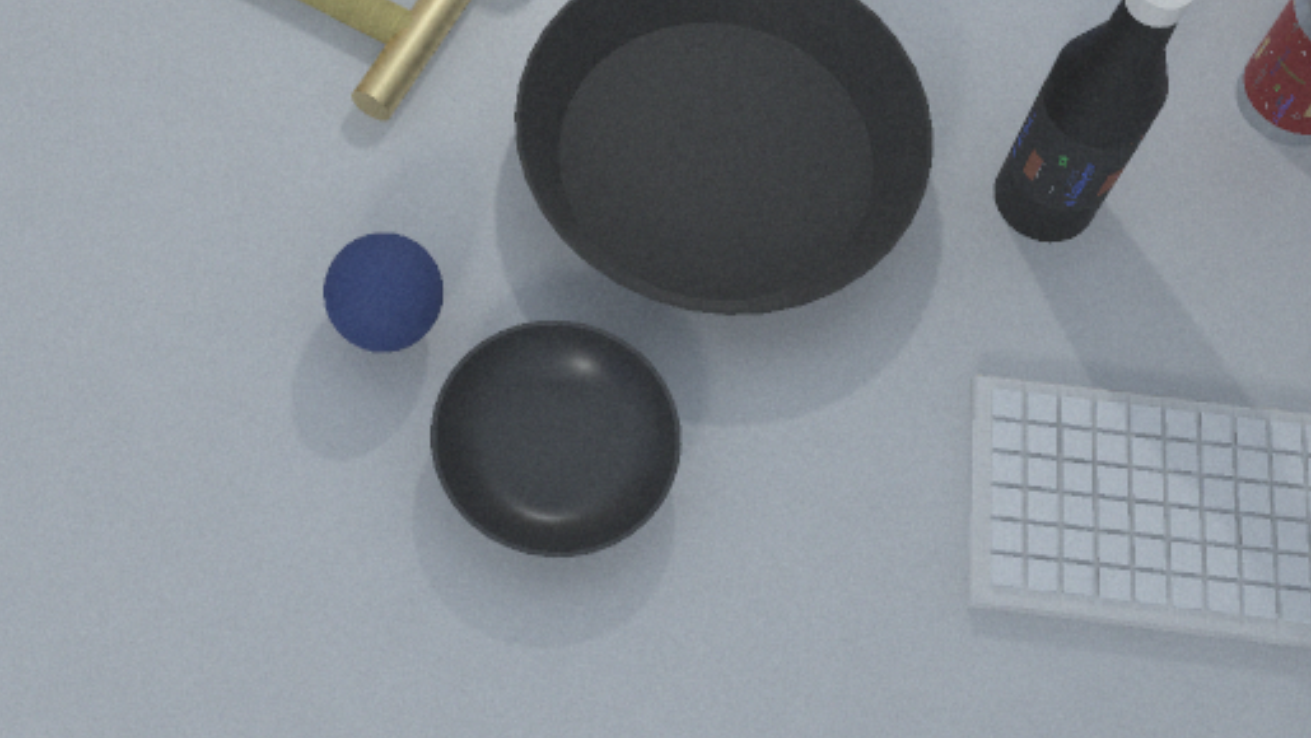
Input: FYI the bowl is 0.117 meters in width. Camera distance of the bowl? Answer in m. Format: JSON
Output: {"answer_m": 0.971}
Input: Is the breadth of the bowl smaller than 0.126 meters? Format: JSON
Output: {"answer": true}
